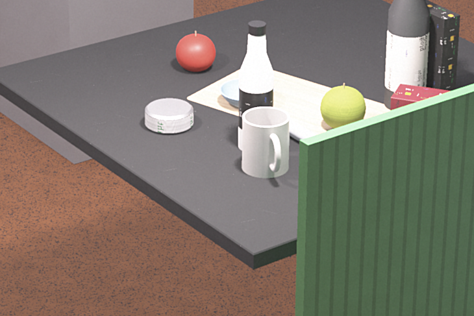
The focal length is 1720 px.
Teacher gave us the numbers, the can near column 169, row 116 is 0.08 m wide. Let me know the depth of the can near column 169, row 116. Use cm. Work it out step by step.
Actual size ~ 8.0 cm (as stated)
Edges: (145, 116), (193, 116)
Size in the image = 193 - 145 = 48 px
Depth = focal length * actual size / size in the image = 1720 * 8.0 / 48 = 286.7 cm
